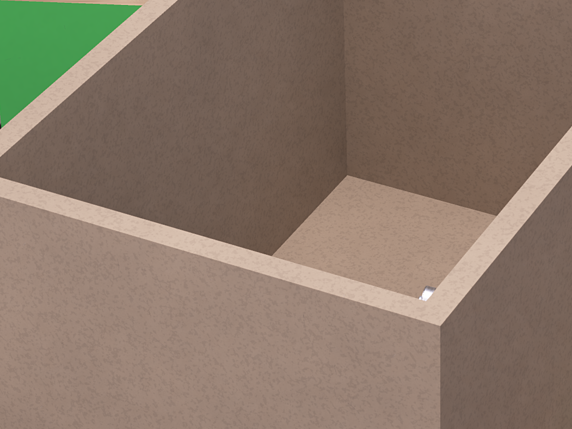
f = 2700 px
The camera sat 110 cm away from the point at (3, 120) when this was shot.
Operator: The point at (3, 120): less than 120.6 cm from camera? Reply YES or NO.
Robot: YES
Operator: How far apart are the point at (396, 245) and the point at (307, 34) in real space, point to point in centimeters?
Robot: 8.8 cm
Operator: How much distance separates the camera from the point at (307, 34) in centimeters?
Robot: 98.9 cm
